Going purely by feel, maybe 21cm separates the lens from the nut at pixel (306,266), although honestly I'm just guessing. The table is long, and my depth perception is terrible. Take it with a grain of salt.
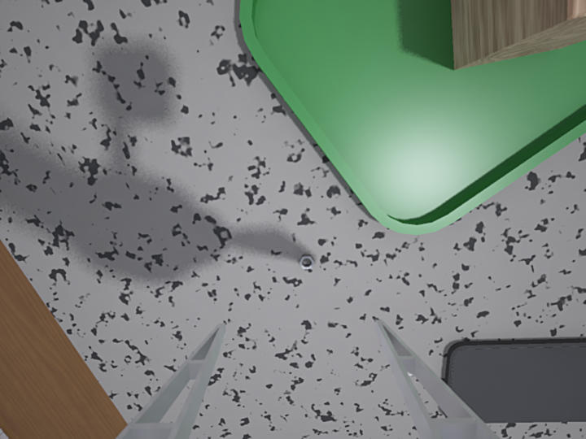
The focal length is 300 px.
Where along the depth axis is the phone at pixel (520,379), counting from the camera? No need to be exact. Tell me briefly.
The depth is 23cm.

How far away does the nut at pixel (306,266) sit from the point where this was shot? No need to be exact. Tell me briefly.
Its depth is about 22cm.

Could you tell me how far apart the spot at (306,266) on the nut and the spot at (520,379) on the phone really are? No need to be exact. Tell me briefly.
~19cm

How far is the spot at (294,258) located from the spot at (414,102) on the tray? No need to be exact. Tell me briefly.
Around 13cm.

